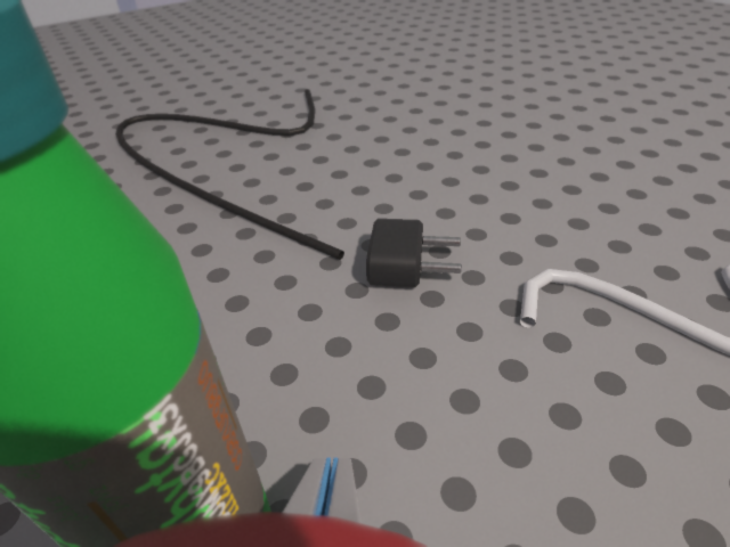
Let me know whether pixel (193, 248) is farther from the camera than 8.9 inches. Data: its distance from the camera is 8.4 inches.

no

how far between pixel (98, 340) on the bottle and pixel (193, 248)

6.4 inches

